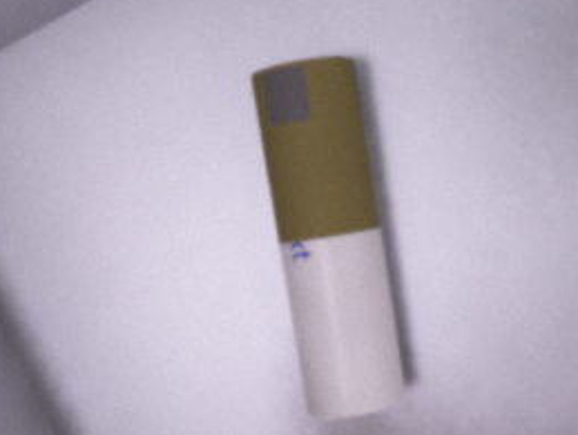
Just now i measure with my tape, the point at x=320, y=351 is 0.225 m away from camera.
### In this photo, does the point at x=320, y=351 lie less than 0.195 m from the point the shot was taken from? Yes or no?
No.

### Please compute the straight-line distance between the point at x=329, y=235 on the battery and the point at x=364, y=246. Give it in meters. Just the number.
0.009

